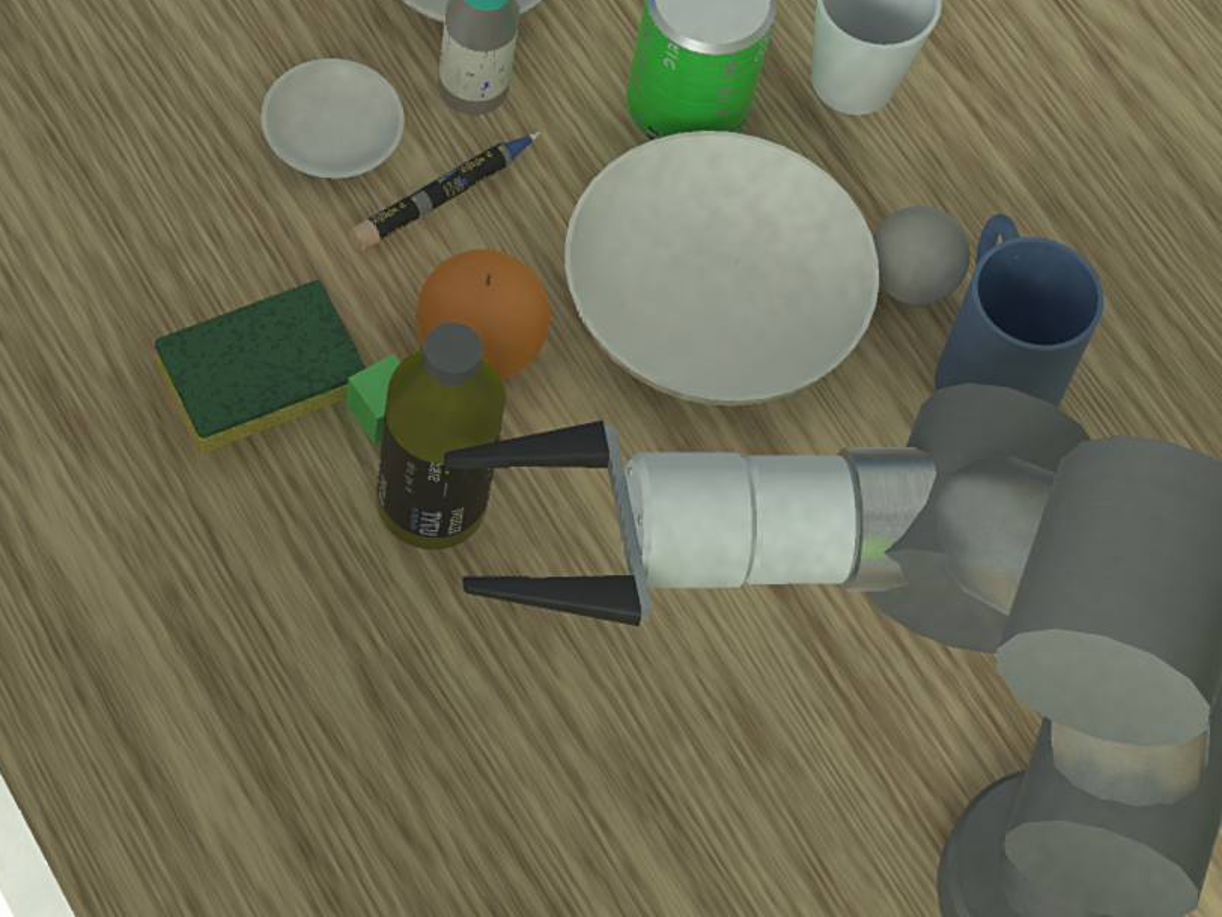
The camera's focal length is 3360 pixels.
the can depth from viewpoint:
1.9 m.
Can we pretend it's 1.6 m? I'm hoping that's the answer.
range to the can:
1.9 m.
